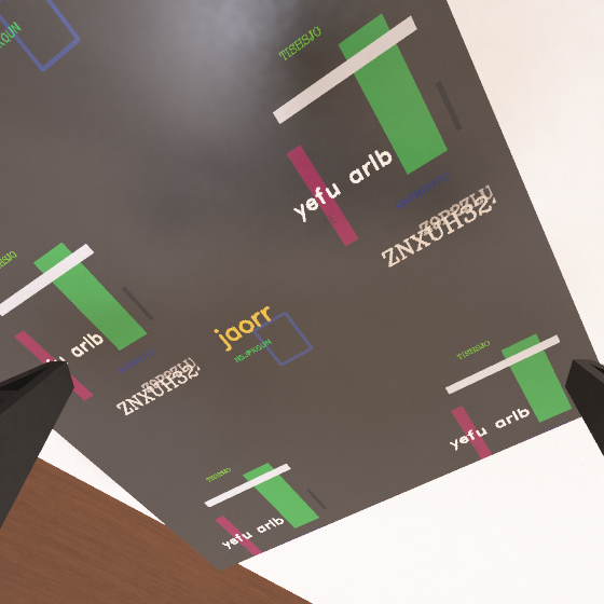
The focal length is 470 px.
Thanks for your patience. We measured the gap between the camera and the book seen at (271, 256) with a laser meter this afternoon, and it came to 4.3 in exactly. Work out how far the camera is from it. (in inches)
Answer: 4.3 in
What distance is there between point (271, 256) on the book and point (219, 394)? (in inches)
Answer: about 1.7 in
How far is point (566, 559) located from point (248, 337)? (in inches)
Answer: about 7.5 in
